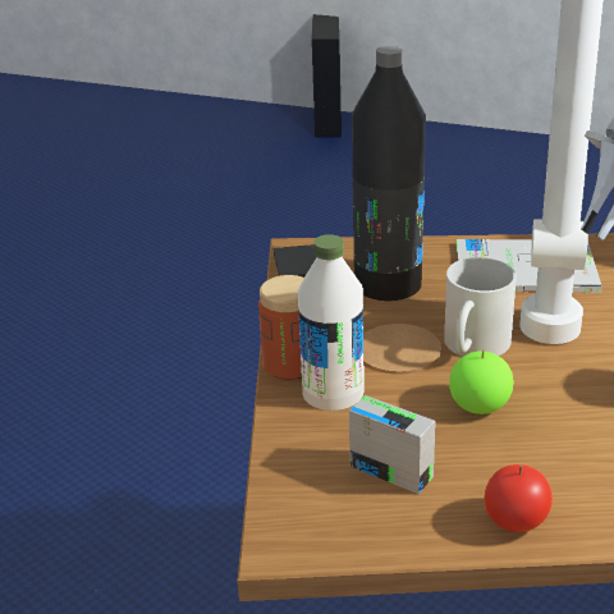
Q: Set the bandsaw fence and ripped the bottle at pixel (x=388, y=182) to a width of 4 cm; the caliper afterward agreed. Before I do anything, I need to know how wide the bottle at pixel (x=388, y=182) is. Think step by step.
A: Actual span = 4.0 cm (as stated)
So the width is 4.0 cm.
